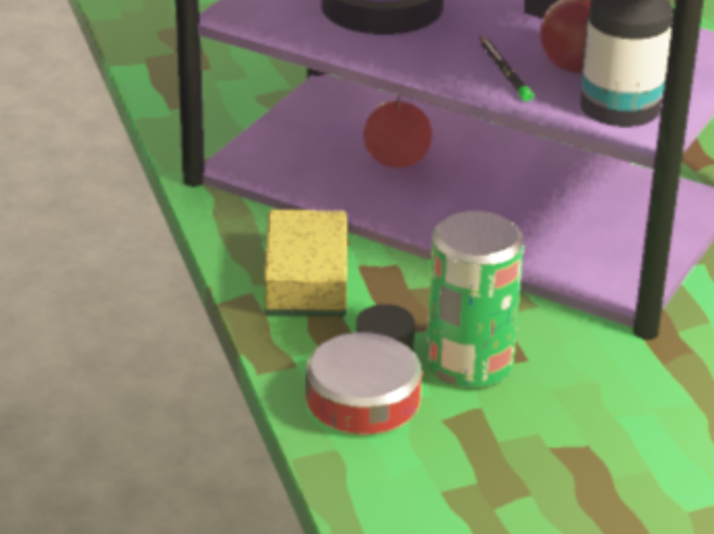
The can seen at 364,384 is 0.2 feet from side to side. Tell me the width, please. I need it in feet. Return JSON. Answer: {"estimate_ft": 0.2}
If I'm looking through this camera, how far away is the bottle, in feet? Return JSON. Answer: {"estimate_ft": 3.3}
